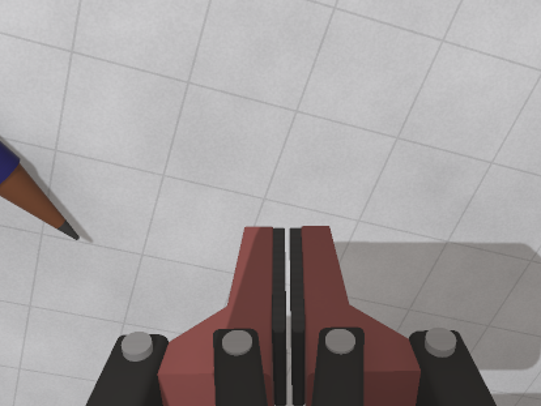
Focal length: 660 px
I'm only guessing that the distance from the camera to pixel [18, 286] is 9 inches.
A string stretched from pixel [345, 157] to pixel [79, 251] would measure 3 inches.
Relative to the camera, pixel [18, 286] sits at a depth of 8 inches.
